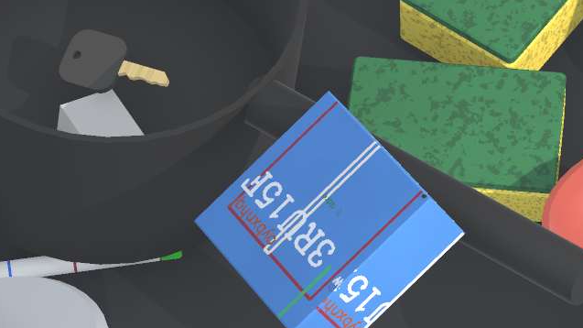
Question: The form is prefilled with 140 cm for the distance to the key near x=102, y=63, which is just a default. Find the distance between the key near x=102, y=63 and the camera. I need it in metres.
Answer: Roughly 1.73 m.

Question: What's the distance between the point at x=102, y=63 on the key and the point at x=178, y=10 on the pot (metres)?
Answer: Roughly 0.06 m.

